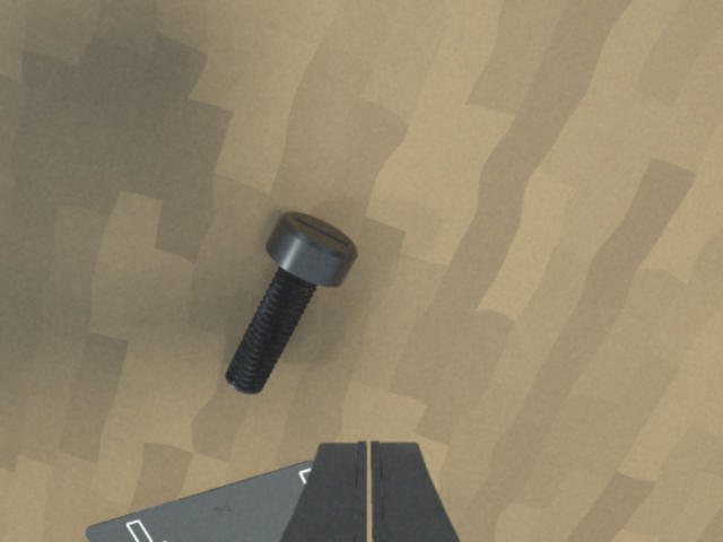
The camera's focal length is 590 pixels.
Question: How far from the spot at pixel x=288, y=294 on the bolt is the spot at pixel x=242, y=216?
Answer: Around 2.7 centimetres.

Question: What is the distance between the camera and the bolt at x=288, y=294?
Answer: 15.3 centimetres, roughly.

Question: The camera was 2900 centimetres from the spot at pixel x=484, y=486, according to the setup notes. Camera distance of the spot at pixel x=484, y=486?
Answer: 2900 centimetres can't be right. It looks like about 19.5 centimetres.

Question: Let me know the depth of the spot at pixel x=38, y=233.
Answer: Estimated at 16.6 centimetres.

